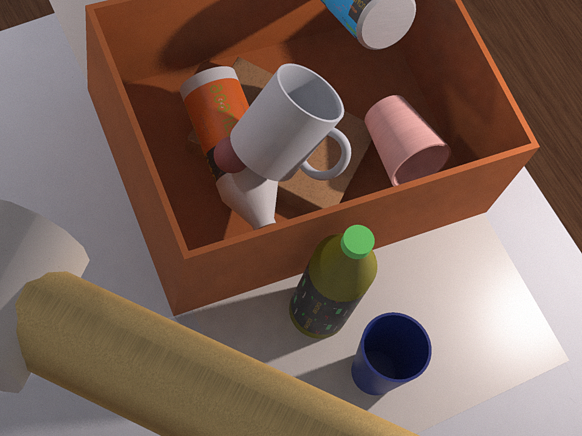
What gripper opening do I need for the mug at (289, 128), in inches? I'd put it at 4.6 inches.
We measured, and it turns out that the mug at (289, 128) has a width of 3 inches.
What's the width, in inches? 3 inches, as you mentioned.
